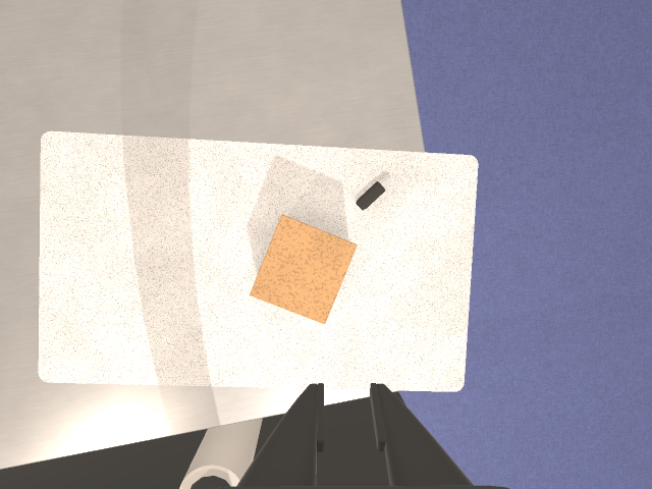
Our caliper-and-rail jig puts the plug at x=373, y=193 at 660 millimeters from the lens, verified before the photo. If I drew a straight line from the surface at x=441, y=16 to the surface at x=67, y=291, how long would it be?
I get 1576 millimeters.
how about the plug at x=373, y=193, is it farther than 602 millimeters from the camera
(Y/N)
Y
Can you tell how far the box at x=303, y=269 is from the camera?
It's 560 millimeters away.
